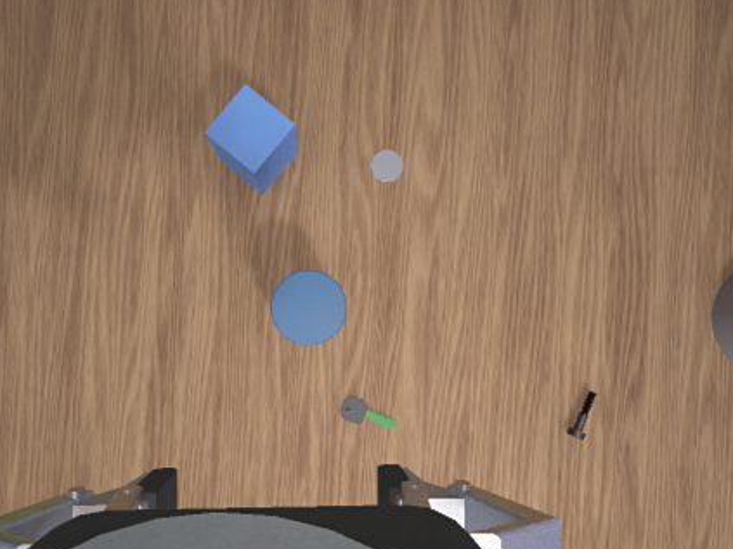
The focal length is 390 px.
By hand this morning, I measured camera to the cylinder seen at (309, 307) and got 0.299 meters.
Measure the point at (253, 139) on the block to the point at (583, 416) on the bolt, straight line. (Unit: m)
0.379 meters
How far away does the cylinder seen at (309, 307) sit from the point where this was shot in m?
0.299 meters
